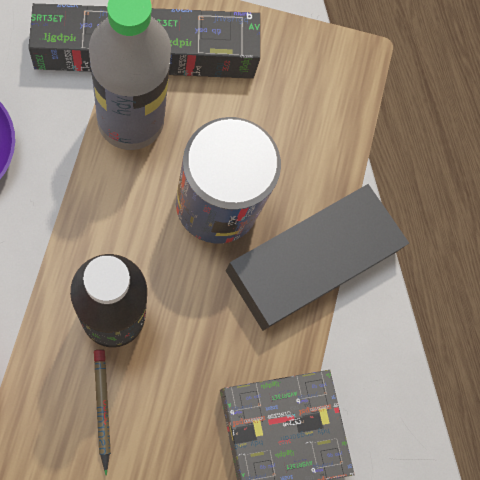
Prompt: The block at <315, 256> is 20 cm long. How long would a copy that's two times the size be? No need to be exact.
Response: 40 cm

